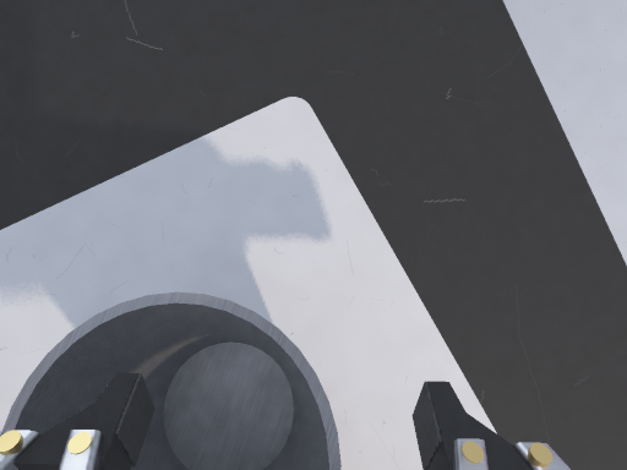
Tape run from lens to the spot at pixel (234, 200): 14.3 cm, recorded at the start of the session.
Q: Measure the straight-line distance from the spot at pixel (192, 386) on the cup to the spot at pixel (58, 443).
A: approximately 6.4 cm
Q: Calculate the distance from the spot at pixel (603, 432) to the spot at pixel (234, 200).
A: approximately 14.2 cm
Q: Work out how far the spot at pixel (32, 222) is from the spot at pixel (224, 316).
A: approximately 10.1 cm
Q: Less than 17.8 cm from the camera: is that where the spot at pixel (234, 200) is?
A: yes
